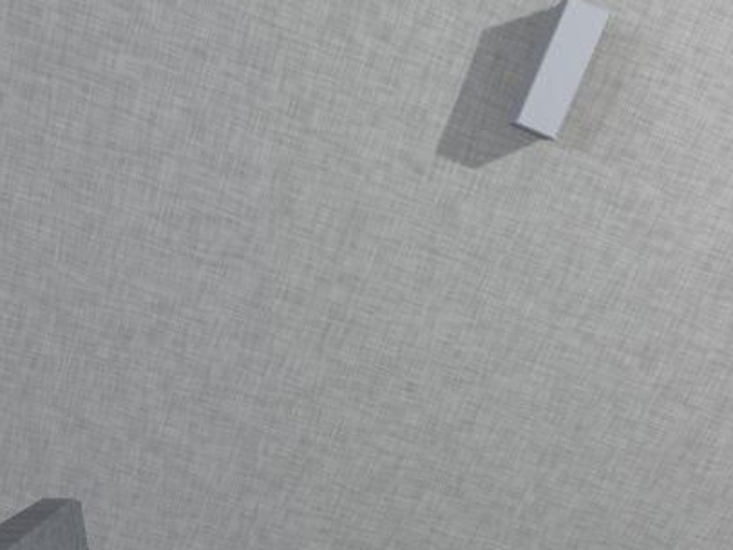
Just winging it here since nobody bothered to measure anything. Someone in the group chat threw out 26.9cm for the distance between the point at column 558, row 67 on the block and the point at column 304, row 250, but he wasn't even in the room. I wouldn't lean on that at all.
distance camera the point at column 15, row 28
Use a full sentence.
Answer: Relative to the camera, the point at column 15, row 28 sits at a depth of 32.5cm.
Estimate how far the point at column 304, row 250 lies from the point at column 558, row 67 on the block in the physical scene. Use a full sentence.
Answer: Measured in 3D, the distance from the point at column 558, row 67 on the block to the point at column 304, row 250 is 14.8cm.
